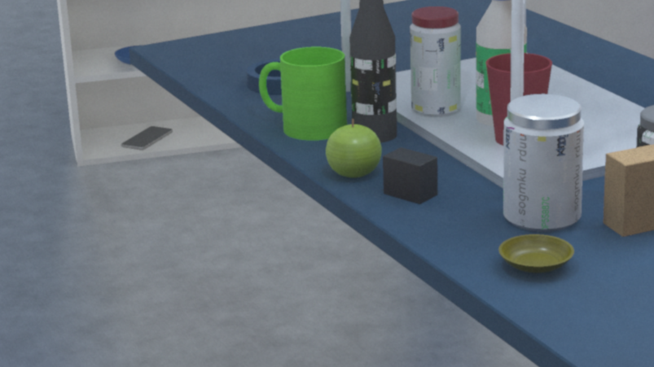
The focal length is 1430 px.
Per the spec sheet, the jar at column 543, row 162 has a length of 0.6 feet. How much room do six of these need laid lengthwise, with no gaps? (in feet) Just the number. 3.6
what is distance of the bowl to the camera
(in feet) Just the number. 6.1
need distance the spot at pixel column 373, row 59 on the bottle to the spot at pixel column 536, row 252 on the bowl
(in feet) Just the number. 1.6
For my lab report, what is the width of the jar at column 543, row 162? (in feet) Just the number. 0.3
